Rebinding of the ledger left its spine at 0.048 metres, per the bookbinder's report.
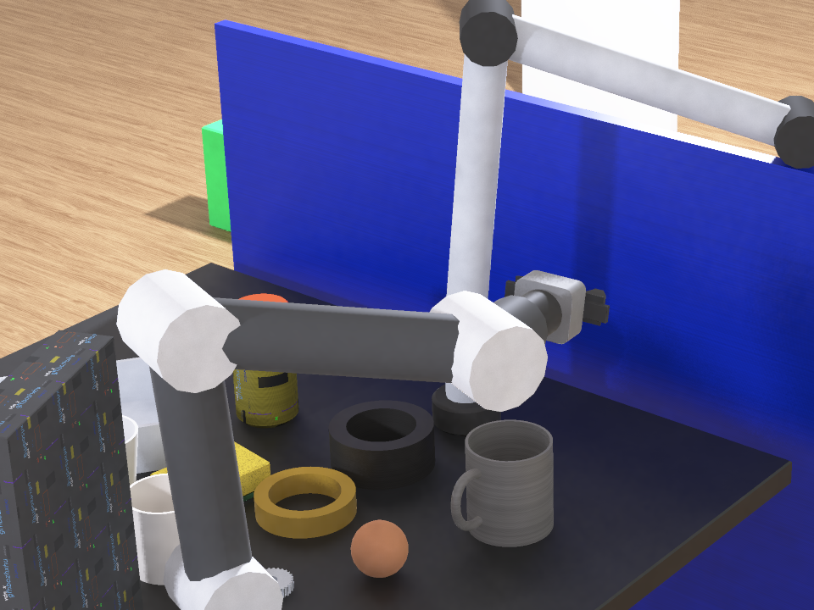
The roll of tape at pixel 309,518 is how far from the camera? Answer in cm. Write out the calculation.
Real span ~ 10.4 cm
Endpoints: (255, 505), (355, 499)
Span in the image = sqrt((355 - 255)**2 + (505 - 499)**2) = 100 px
Focal length ~ 2050 px
Depth = focal length * real span / span in the image = 2050 * 10.4 / 100 = 213.2 cm
